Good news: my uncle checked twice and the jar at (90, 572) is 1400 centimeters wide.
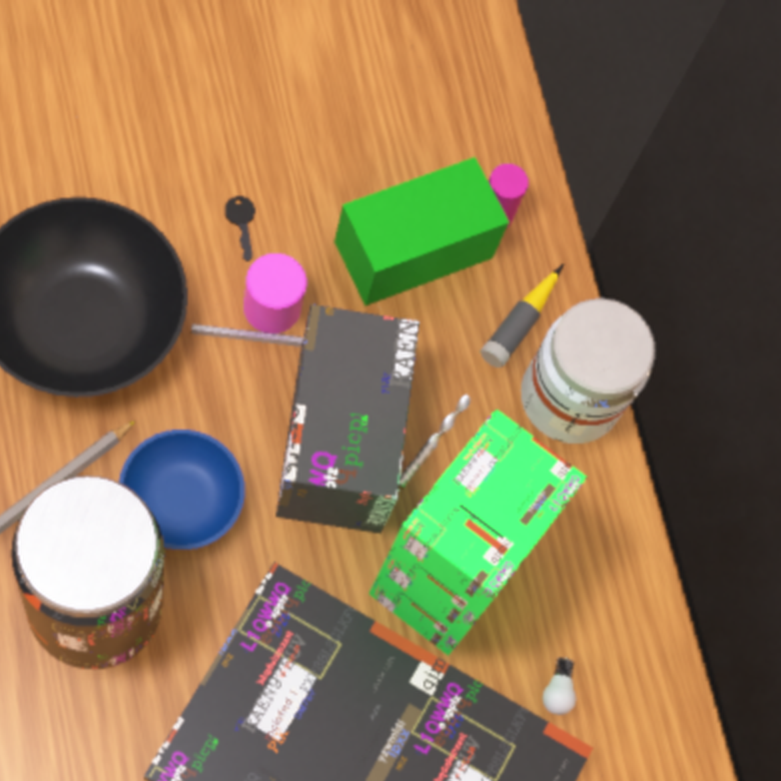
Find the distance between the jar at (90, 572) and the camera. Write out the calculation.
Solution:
1400 centimeters can't be right, so I'll go by the picture.
True size ≈ 8.3 cm
Endpoints: (14, 572), (162, 572)
Size in pixels = 162 − 14 = 148 px
Focal length ≈ 1700 px
Depth = focal length × true size / size in pixels = 1700 × 8.3 / 148 = 95.3 cm
